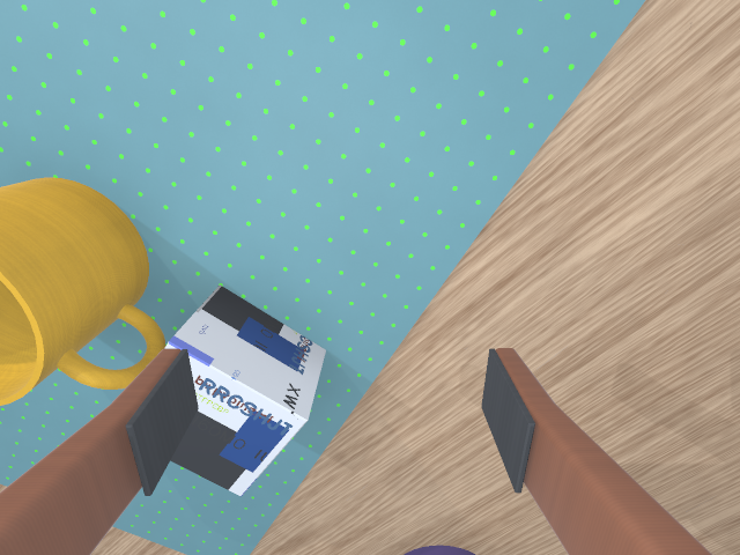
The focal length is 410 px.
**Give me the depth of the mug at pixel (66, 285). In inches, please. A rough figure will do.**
7 inches.

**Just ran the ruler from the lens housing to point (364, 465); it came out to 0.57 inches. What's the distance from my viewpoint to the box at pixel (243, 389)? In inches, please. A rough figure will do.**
8 inches.

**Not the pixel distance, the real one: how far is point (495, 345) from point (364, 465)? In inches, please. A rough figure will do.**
6 inches.

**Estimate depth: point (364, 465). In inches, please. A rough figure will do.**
0.57 inches can't be right. It looks like about 12 inches.

